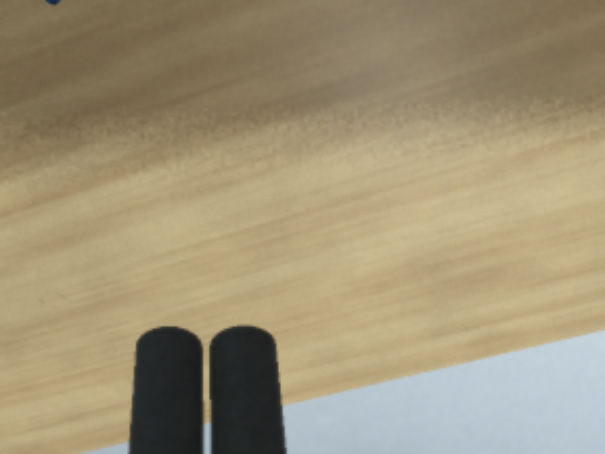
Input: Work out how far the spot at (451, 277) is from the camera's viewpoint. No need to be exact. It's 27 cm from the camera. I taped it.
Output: 27 cm
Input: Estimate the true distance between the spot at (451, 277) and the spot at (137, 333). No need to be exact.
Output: 11 cm
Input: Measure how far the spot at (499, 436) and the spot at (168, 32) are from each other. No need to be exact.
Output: 158 cm
